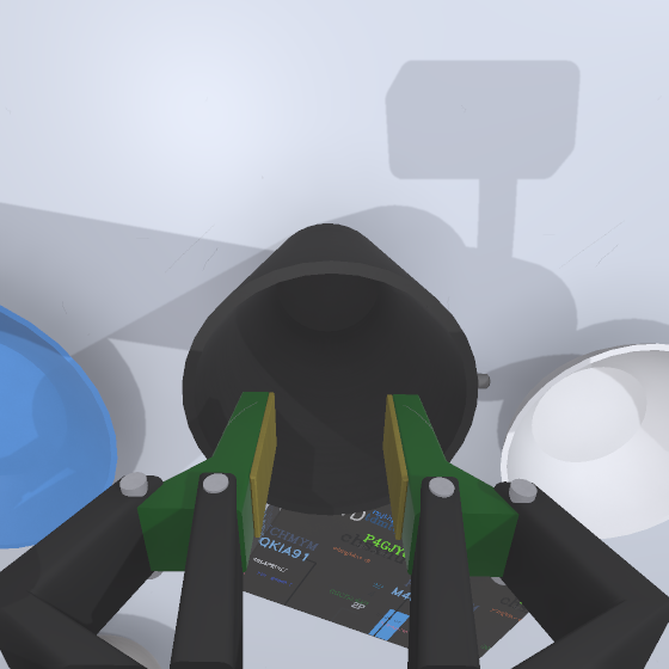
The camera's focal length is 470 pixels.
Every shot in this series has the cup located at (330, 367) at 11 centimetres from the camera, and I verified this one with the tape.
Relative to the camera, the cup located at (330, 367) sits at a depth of 11 centimetres.
